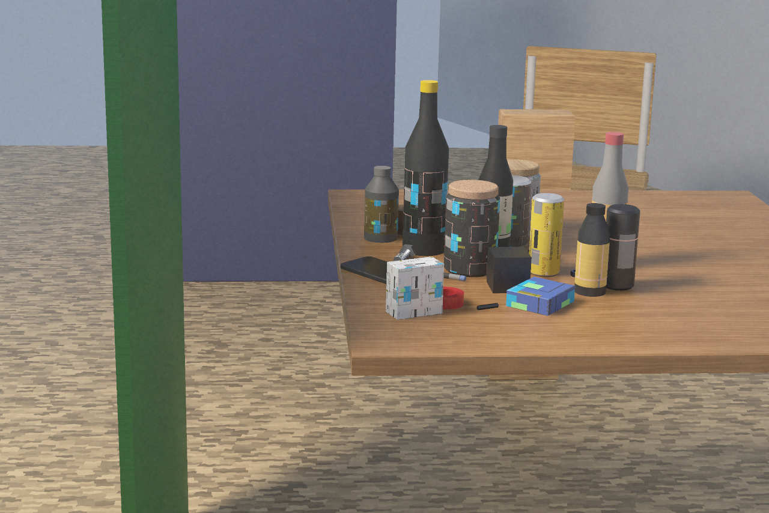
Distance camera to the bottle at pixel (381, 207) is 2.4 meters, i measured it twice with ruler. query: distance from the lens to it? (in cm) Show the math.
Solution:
Depth ~ 240.0 cm (given)
There's nothing to calculate: the depth is 240.0 cm.
